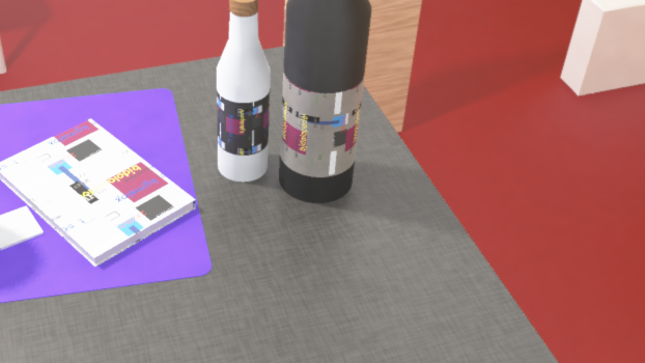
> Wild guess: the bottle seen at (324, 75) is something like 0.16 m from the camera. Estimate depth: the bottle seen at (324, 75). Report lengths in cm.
94.8 cm
